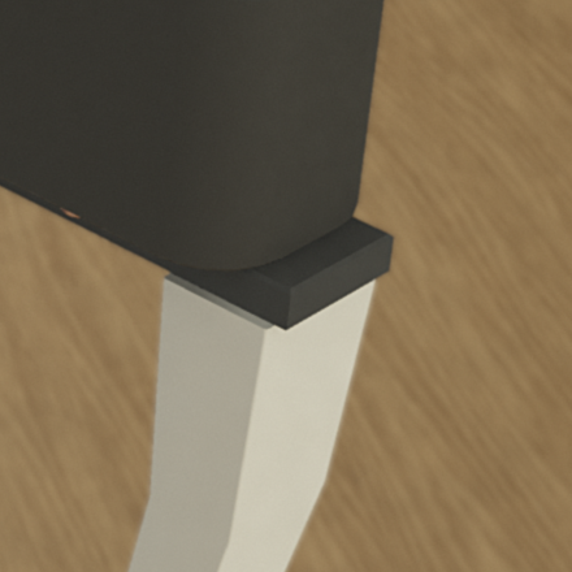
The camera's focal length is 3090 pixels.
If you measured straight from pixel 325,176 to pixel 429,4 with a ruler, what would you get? Around 82.4 inches
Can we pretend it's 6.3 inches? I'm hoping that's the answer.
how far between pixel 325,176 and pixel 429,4 Around 82.4 inches
